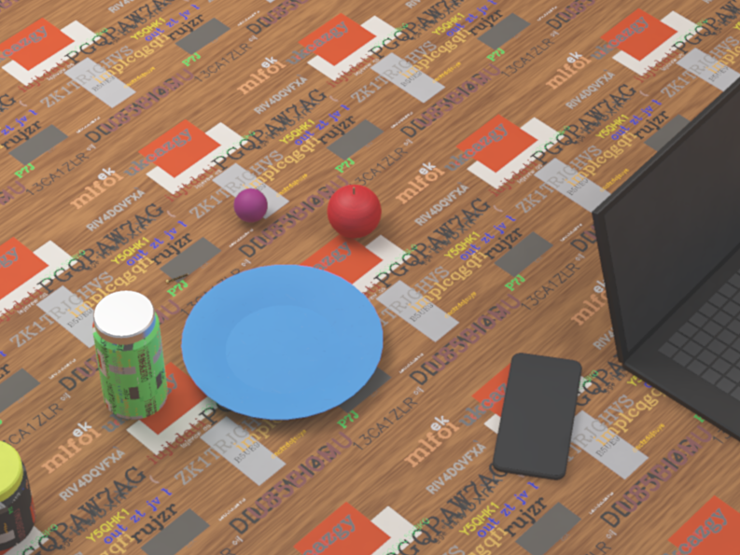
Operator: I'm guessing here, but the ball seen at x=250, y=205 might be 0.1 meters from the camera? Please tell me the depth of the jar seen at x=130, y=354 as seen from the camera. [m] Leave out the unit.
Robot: 2.14
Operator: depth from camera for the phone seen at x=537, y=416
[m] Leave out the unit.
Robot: 2.21
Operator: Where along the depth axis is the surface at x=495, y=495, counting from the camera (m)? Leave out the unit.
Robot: 2.16
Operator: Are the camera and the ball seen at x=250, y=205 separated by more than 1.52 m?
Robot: yep
